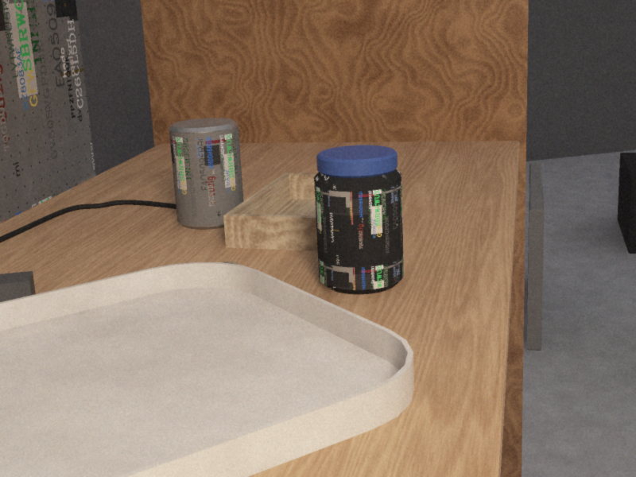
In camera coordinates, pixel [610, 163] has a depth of 180.6 inches.
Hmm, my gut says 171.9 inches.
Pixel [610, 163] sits 180.6 inches from the camera.
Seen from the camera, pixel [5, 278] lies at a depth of 31.4 inches.
